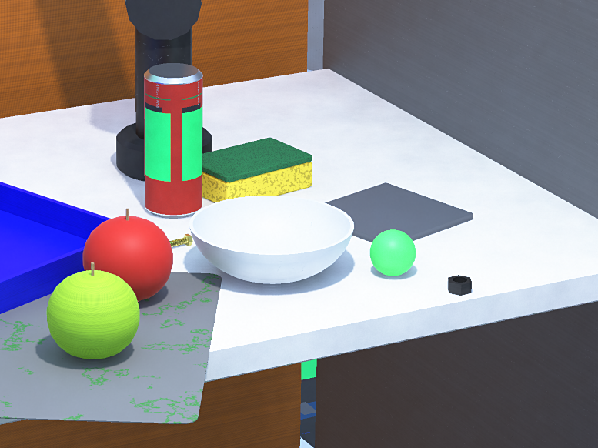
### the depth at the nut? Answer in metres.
2.16 metres

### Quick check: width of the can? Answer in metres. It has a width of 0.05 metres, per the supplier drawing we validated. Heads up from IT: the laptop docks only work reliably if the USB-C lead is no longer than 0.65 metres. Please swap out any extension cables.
0.05 metres

